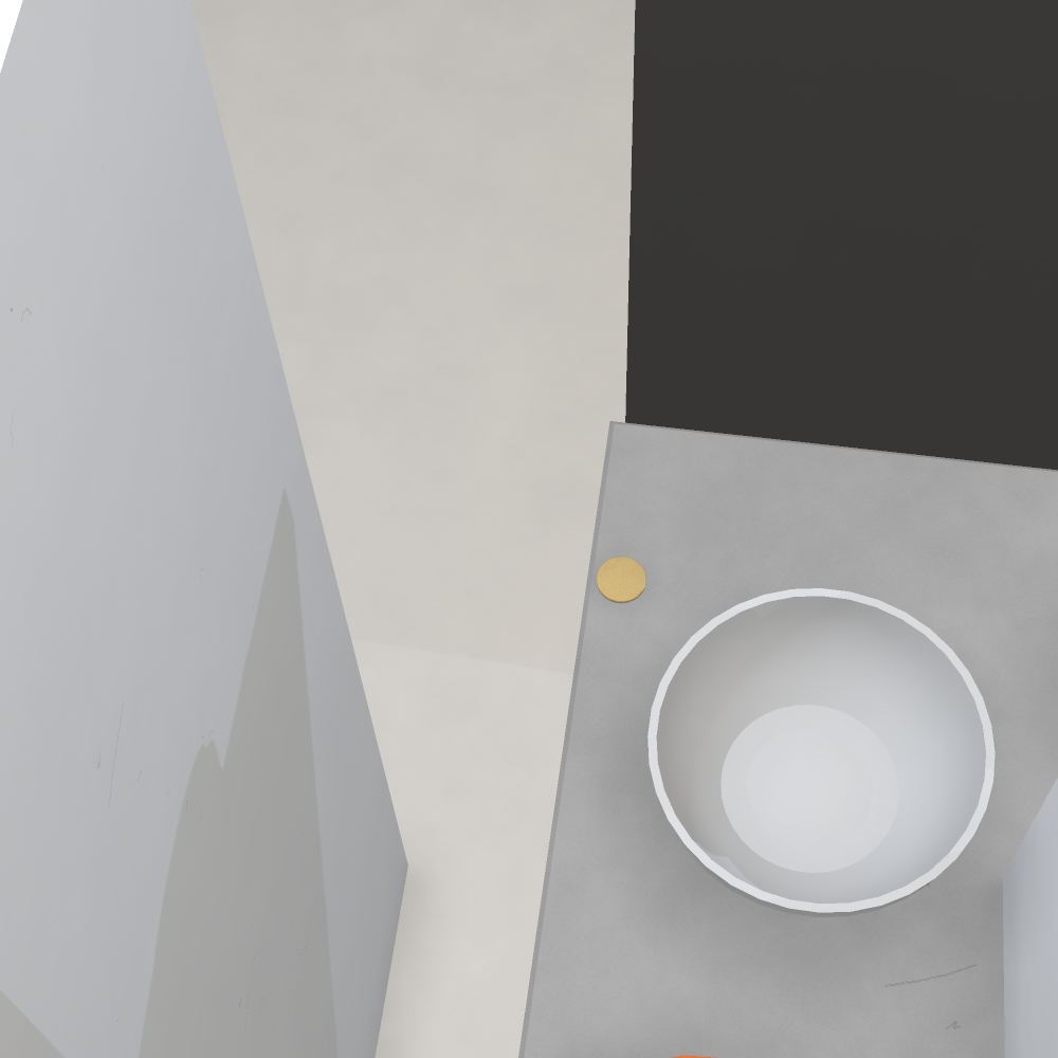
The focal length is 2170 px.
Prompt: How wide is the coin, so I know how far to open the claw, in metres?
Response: 0.018 meters

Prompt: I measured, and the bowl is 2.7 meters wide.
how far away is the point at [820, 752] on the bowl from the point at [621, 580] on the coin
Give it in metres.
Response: 0.099 meters

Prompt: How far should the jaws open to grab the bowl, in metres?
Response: About 0.116 meters, going by the photo. Is 2.7 meters a typo?

